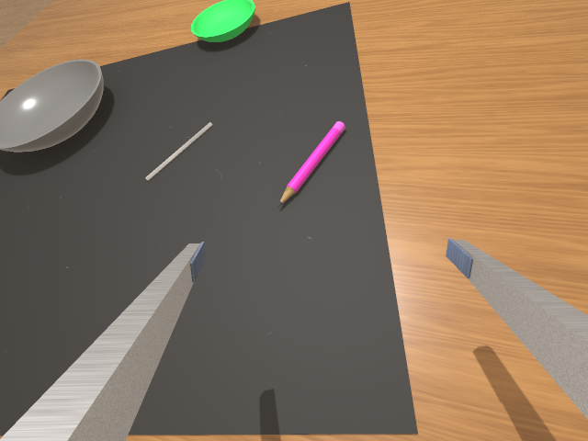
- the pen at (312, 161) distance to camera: 28 cm.
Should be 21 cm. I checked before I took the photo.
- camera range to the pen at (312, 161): 21 cm.
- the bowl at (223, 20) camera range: 34 cm.
